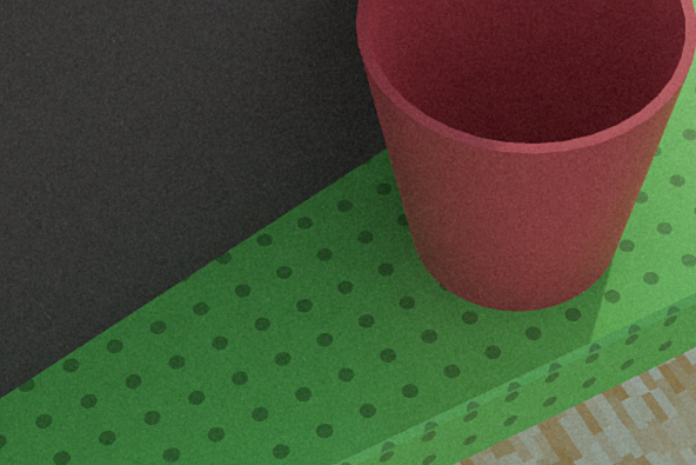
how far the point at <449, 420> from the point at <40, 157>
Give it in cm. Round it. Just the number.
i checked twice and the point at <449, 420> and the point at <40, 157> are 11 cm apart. 11
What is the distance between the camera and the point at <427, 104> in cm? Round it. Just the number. 43
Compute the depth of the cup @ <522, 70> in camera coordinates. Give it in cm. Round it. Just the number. 43
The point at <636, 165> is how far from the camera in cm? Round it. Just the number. 38
